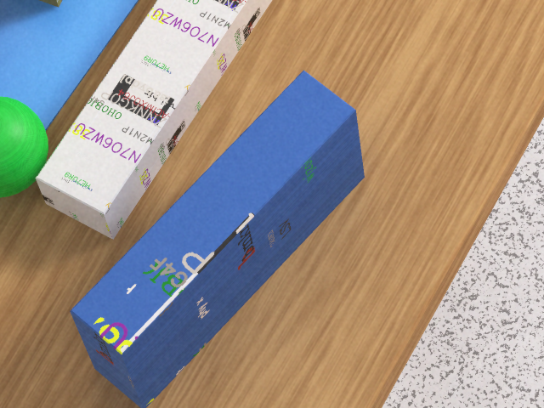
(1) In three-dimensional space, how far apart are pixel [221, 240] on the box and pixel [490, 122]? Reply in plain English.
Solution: Somewhere around 20 cm.
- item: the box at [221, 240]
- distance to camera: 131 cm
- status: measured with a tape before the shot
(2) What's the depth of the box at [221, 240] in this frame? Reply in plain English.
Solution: You said it's 131 cm.
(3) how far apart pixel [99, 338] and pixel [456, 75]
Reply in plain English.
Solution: 27 cm
